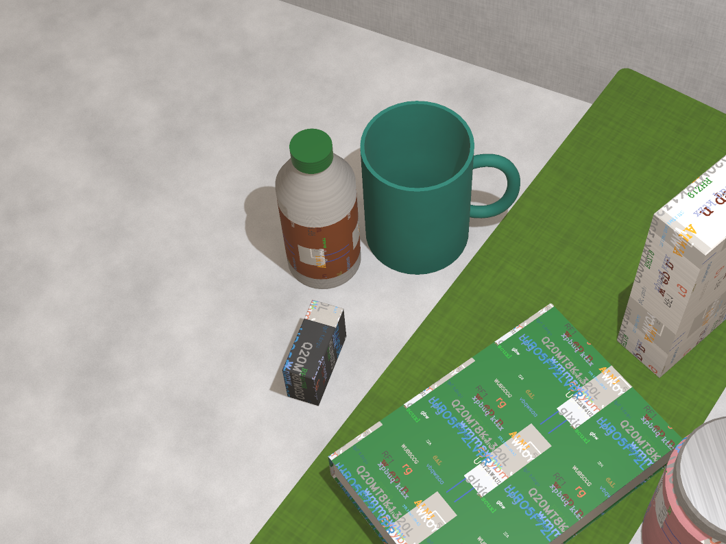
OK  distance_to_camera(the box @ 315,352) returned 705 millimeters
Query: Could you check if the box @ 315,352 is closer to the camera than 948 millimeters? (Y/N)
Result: Y.
